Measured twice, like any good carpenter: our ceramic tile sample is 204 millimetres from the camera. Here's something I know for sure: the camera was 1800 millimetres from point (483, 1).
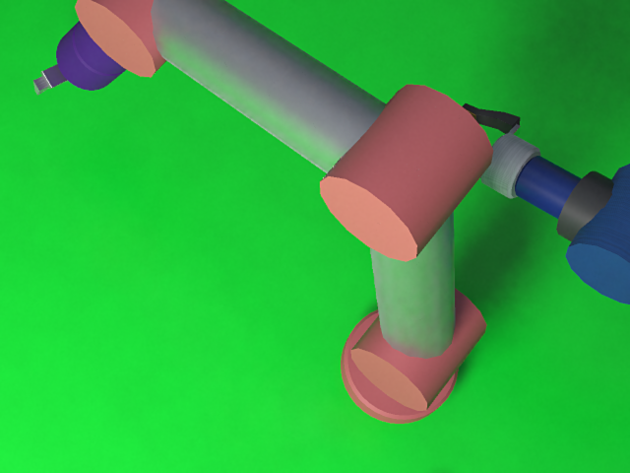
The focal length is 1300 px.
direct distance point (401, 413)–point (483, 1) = 603 millimetres
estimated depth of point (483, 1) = 1800 millimetres
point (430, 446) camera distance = 1590 millimetres
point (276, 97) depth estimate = 1204 millimetres
